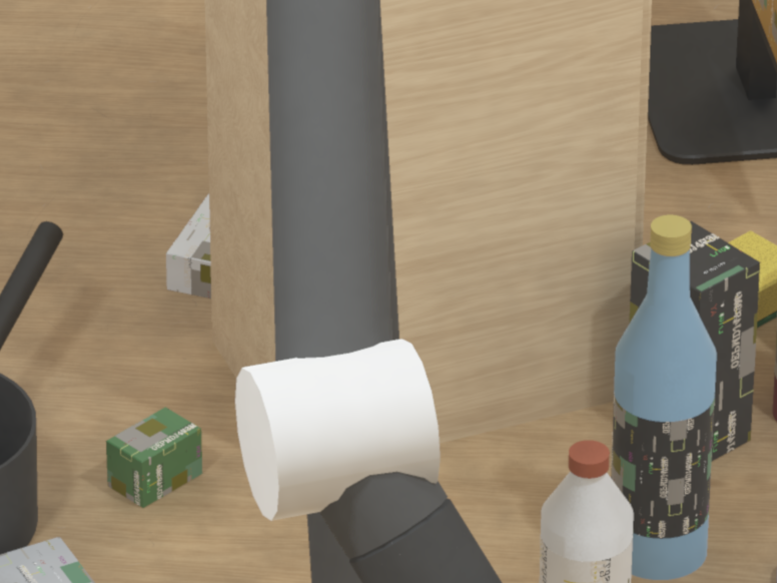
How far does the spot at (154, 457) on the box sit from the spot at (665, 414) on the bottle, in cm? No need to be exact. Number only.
42

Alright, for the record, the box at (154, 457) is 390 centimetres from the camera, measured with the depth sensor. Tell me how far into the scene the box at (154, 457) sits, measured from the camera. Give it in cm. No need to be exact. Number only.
390

